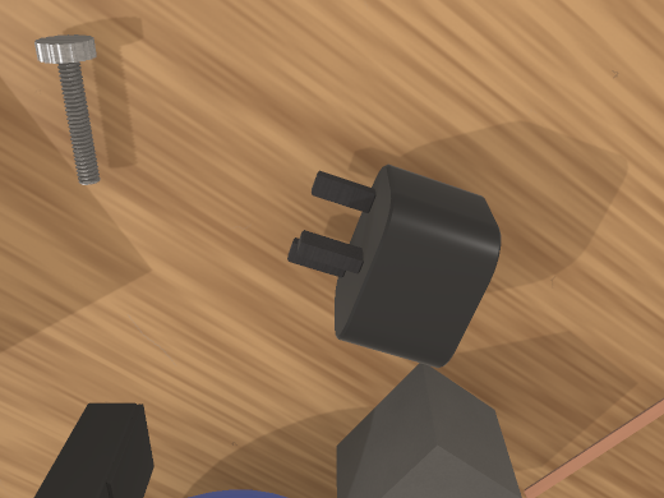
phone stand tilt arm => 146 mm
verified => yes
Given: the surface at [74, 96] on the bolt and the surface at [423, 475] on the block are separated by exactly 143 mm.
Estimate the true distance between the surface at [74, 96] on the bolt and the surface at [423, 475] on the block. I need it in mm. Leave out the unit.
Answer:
143
